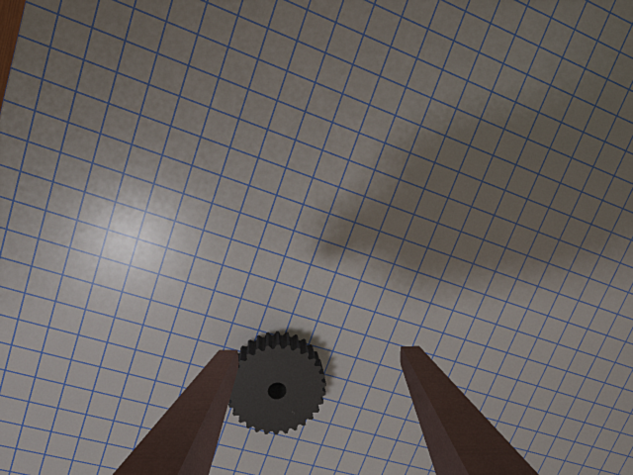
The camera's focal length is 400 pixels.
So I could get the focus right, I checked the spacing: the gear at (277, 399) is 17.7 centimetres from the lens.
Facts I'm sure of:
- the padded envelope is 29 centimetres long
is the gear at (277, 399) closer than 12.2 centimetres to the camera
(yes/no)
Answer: No
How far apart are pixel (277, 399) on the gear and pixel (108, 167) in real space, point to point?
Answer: I get 12.3 centimetres.
